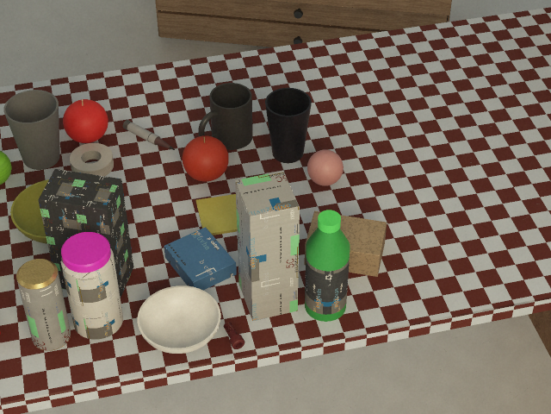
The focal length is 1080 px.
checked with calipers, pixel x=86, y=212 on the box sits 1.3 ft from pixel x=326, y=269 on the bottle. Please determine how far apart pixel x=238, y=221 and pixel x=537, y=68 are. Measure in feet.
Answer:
3 ft.
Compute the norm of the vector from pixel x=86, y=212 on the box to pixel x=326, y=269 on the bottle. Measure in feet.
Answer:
1.3 ft.
